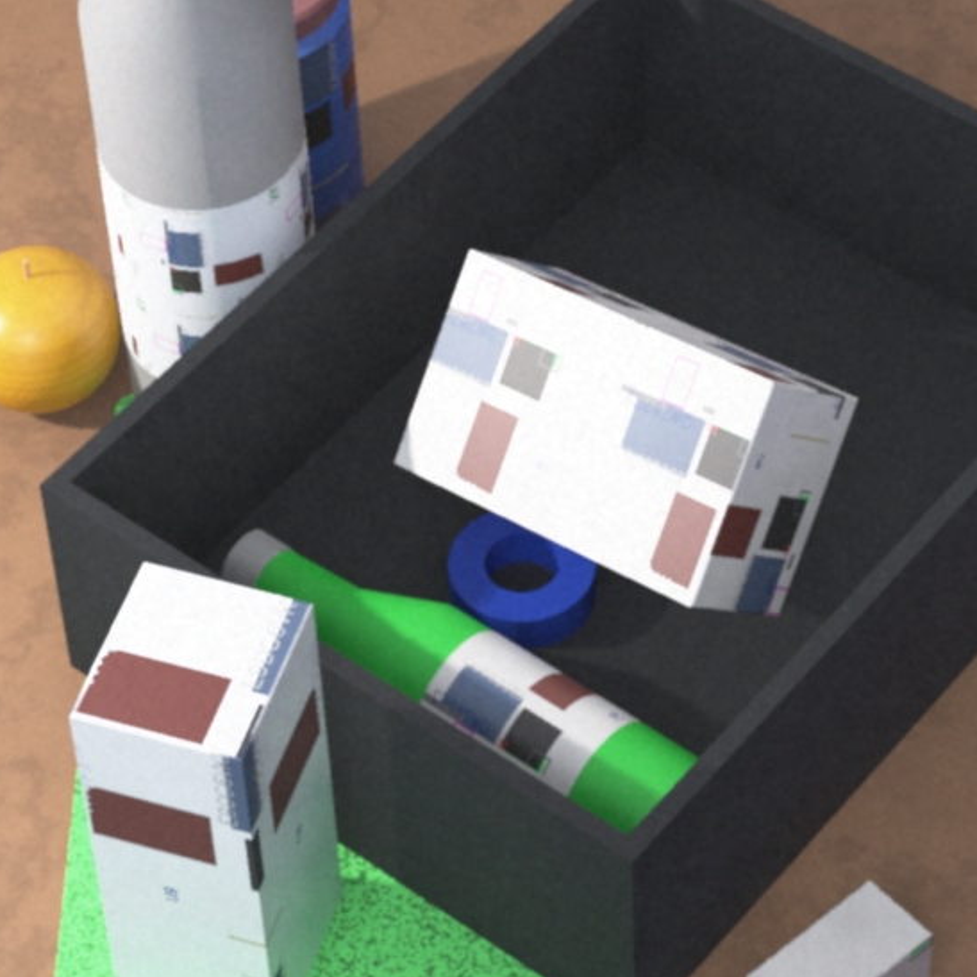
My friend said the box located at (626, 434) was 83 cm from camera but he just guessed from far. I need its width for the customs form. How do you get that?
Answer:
Distance ~ 174.3 cm
Edges: (573, 549), (673, 320)
Apparent size = sqrt((673 - 573)**2 + (549 - 320)**2) = 250 px
Focal length ~ 4280 px
Actual size = distance * apparent size / focal length = 174.3 * 250 / 4280 = 10.2 cm
